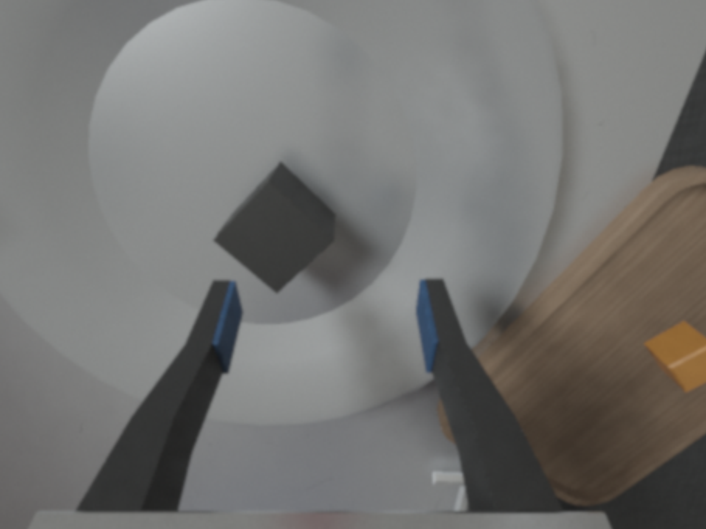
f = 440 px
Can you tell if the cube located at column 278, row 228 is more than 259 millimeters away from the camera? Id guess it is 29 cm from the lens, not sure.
no

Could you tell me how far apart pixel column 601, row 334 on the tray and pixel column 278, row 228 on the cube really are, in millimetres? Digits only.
183

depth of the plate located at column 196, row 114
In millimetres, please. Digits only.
187

